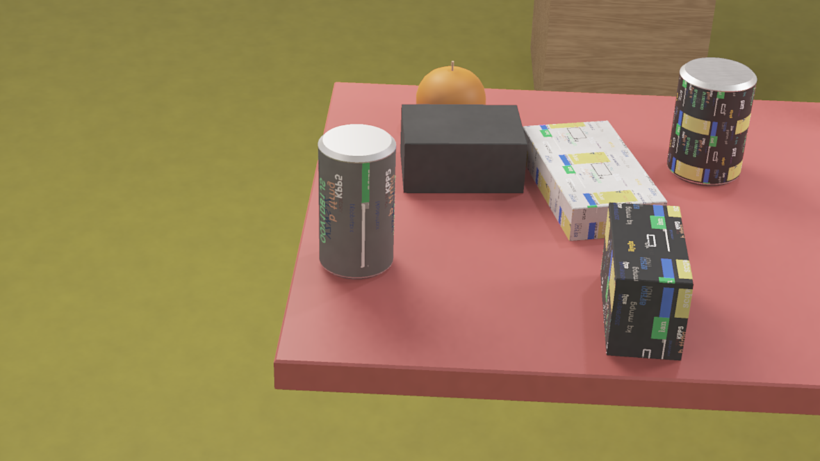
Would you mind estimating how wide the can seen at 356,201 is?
Looks like 0.064 m.
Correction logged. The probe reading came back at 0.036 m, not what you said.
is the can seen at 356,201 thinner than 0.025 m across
Nope.
